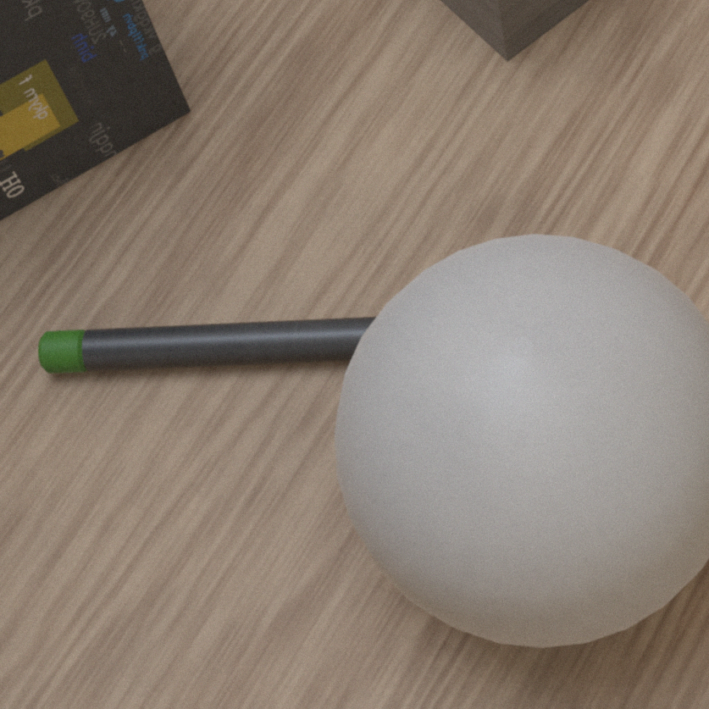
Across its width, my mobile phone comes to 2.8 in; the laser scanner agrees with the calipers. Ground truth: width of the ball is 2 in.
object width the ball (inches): 2
